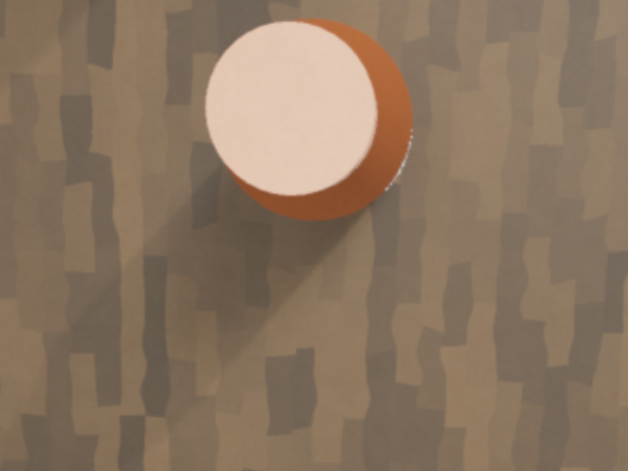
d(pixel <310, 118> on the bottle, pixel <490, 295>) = 14.5 centimeters.
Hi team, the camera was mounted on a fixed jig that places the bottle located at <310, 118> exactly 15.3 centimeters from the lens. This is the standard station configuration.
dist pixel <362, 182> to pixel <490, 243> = 11.1 centimeters.
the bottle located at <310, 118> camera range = 15.3 centimeters.
